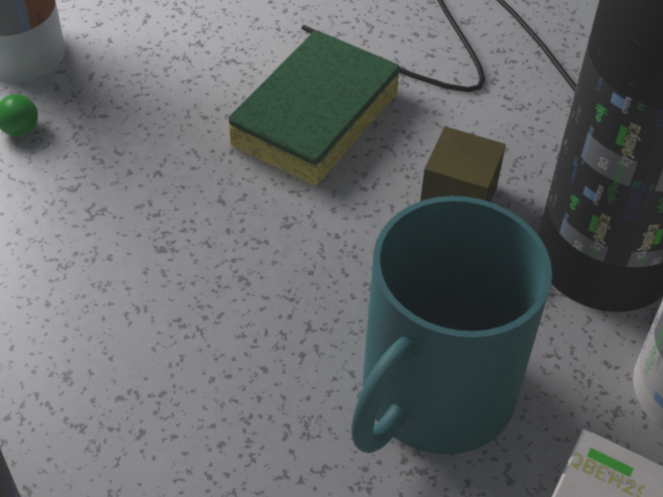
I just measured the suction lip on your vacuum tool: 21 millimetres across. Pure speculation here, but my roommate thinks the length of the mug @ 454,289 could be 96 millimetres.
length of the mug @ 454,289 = 127 millimetres
